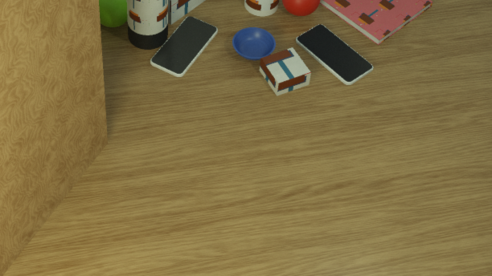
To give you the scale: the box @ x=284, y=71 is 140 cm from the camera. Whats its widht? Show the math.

Distance = 140.0 cm, as given
Edge pixels: (265, 78), (305, 64)
Span in the image = √((305 - 265)² + (78 - 64)²) = 42 px
Focal length ≈ 970 px
Actual span = distance × span in the image / focal length = 140.0 × 42 / 970 = 6.1 cm
